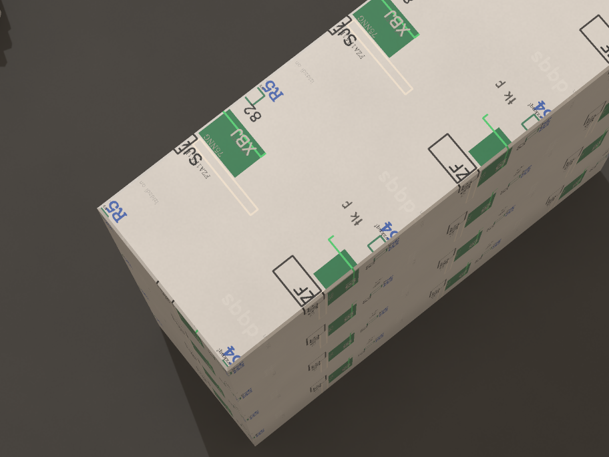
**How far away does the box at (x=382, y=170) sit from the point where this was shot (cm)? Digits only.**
53.4

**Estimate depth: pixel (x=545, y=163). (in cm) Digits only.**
61.3

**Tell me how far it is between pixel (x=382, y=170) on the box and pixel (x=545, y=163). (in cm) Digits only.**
9.5

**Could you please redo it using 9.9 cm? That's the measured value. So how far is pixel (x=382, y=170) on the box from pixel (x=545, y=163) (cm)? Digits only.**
9.9

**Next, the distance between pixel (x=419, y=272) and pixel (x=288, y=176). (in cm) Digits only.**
10.7

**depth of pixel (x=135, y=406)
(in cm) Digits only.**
74.9

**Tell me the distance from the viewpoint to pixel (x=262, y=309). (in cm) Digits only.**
54.8

